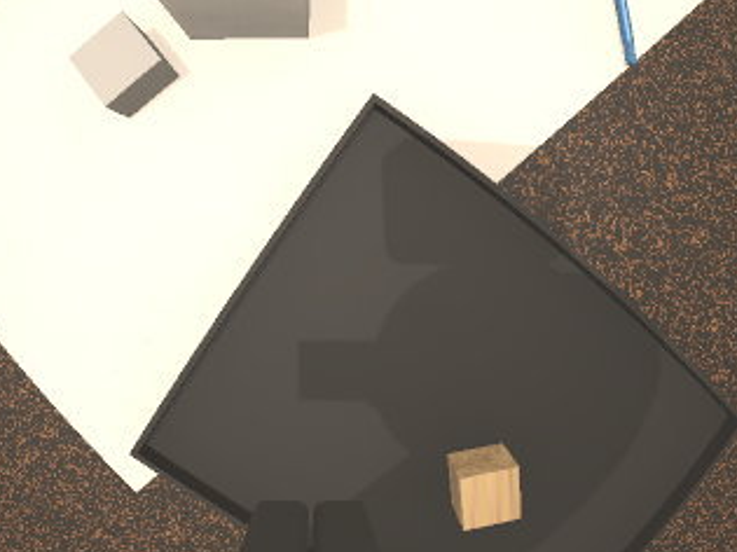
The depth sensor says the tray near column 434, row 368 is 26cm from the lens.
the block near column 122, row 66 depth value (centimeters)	21
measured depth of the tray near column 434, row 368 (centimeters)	26
